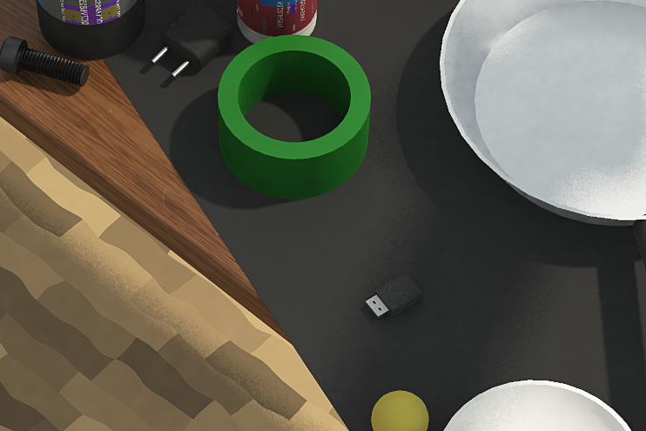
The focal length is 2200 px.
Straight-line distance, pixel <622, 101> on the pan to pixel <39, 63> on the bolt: 1.3 ft.
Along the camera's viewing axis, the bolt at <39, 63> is 5 ft out.
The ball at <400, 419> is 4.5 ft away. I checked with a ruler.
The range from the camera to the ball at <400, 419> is 4.5 ft.
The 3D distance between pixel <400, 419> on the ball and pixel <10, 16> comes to 1.4 ft.
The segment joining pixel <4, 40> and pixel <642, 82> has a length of 1.5 ft.
